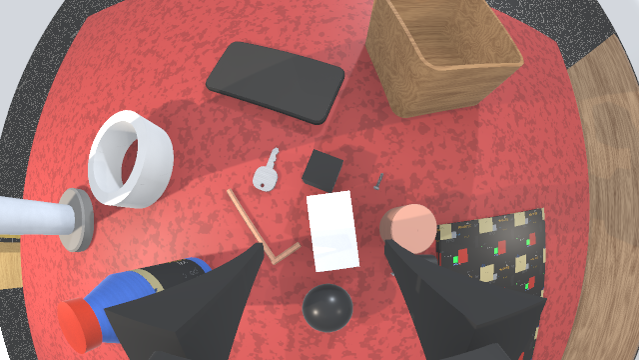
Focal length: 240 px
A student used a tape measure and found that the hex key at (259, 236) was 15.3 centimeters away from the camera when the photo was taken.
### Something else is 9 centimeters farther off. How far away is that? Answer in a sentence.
That would be 24.3 centimeters.

